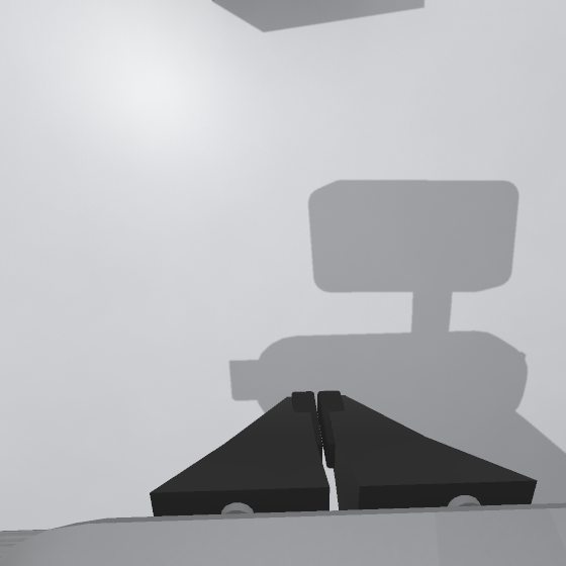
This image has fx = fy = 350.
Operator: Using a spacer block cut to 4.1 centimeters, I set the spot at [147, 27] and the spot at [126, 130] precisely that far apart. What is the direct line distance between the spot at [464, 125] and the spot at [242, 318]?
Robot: I get 13.9 centimeters.
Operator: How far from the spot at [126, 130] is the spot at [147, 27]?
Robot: I get 4.1 centimeters.
